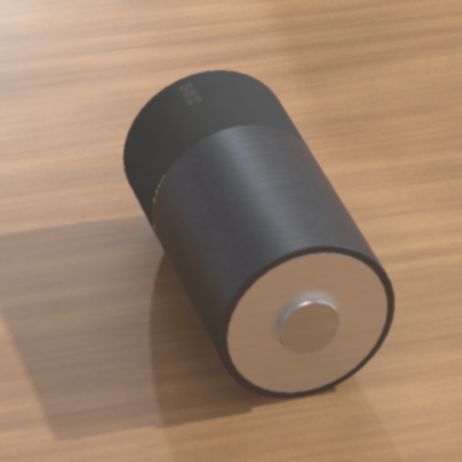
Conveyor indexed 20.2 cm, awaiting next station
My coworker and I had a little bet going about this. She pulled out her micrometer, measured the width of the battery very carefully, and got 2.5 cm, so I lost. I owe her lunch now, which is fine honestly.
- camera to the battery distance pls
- That's 39.7 cm.
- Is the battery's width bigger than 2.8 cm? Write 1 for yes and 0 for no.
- 0
